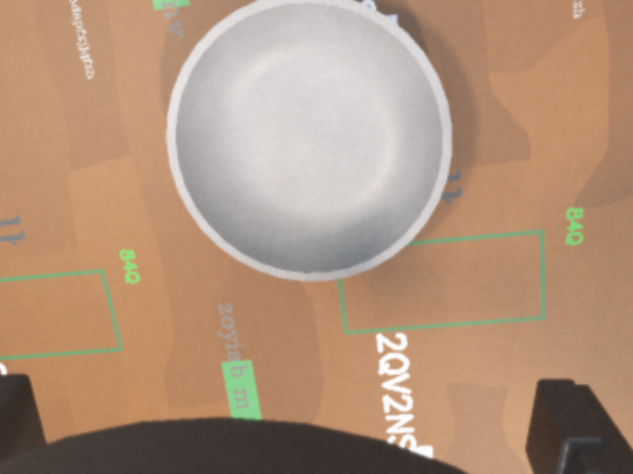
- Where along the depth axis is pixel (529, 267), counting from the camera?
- 0.24 meters.
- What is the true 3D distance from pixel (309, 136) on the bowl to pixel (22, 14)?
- 0.11 meters.
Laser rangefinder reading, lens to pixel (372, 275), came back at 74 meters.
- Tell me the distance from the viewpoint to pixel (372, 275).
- It looks closer to 0.24 meters, so I'd double-check that 74 meters.
